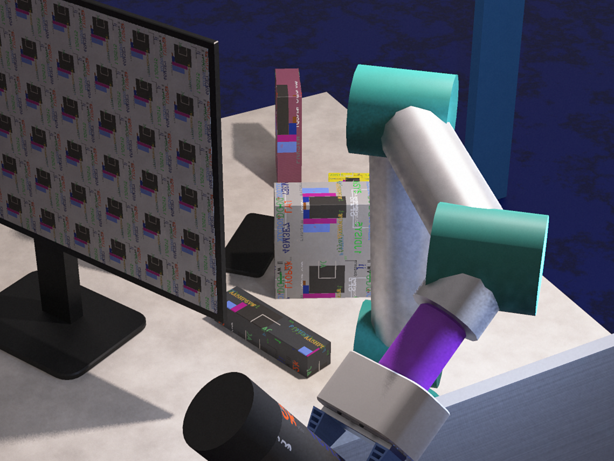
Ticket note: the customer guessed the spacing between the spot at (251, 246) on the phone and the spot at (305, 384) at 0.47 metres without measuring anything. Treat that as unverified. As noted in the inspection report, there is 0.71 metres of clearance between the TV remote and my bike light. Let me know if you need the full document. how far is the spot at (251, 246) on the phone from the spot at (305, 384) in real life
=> ~0.32 metres
